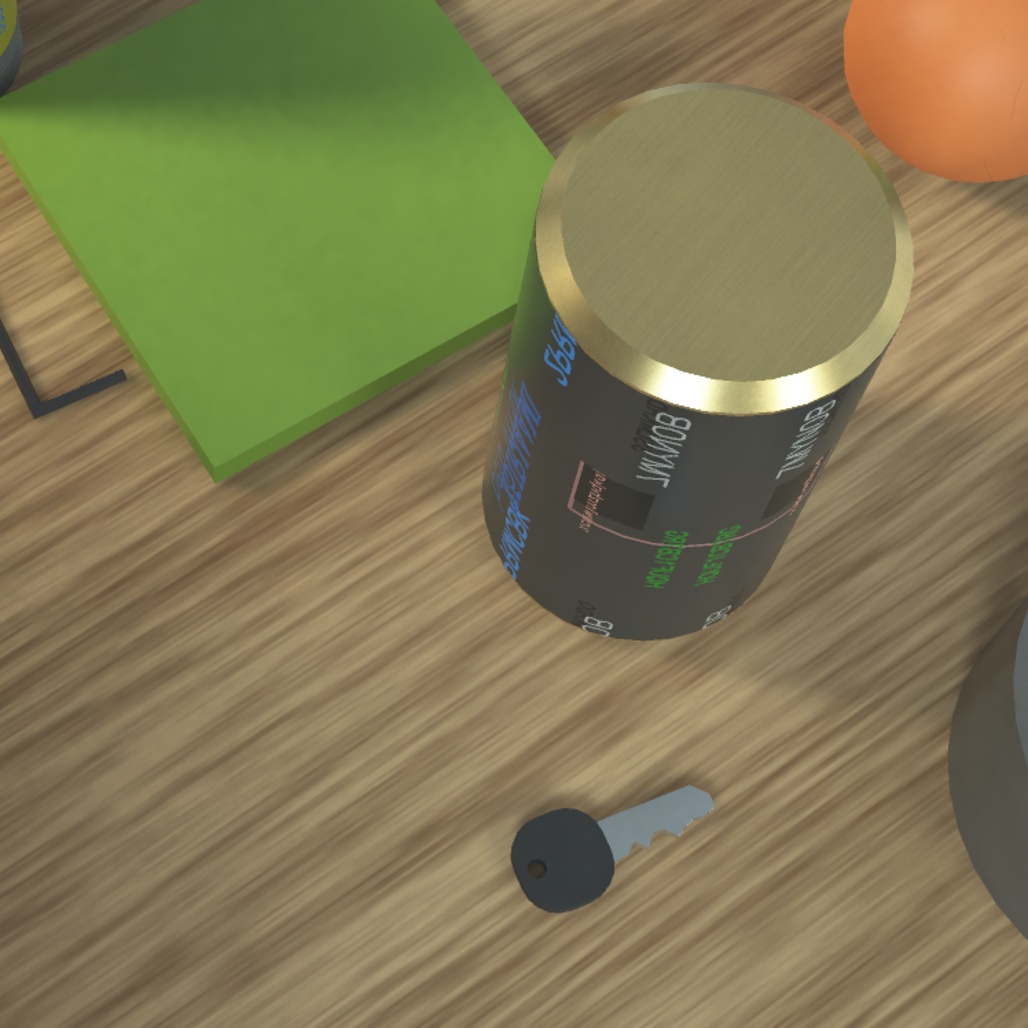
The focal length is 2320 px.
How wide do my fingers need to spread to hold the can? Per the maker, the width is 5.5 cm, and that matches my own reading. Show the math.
Physical size = 5.5 cm (from the question)
So the width is 5.5 cm.
